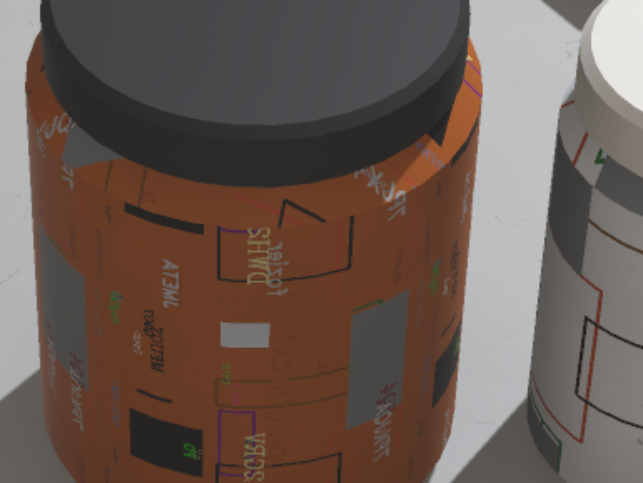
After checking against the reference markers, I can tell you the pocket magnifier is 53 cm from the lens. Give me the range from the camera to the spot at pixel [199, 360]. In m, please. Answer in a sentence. I'd estimate 0.554 m.
